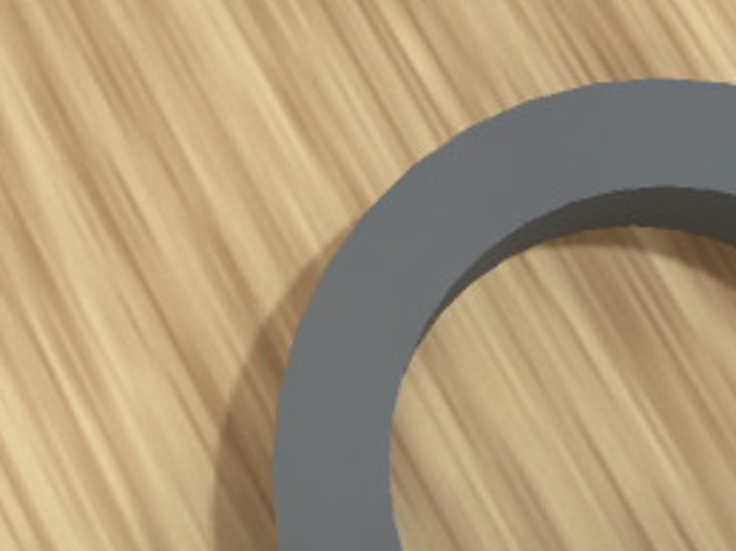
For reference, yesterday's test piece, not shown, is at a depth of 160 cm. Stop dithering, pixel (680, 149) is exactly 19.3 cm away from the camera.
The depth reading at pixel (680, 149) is 19.3 cm.
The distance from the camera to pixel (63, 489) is 20.4 cm.
